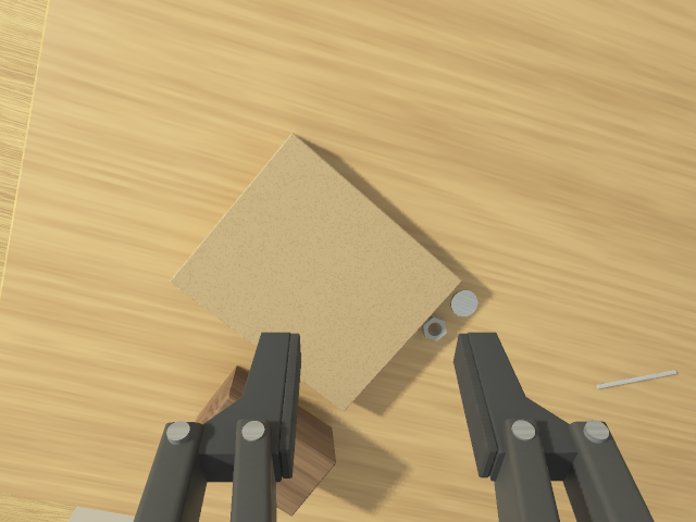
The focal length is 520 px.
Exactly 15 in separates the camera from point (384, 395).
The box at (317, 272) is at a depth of 13.1 in.
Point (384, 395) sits 15 in from the camera.
